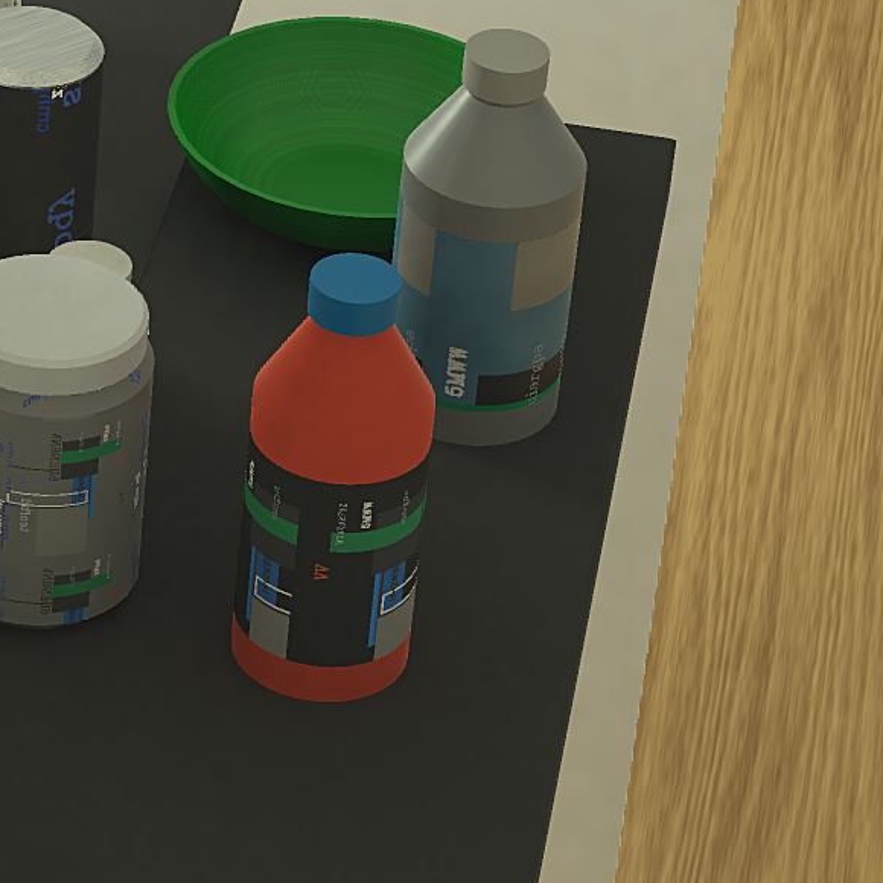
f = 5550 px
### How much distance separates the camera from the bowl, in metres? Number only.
2.18

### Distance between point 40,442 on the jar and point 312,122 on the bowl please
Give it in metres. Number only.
0.36

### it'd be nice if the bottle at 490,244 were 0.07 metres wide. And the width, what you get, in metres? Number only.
0.06

